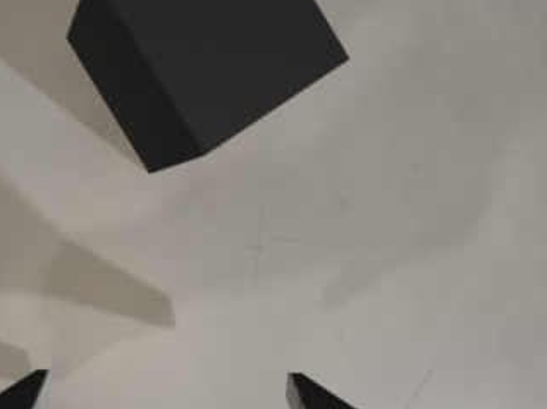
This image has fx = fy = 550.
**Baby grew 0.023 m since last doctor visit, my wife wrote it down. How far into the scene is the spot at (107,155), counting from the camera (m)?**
0.152 m.

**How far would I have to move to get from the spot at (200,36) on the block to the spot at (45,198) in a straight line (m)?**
0.066 m.

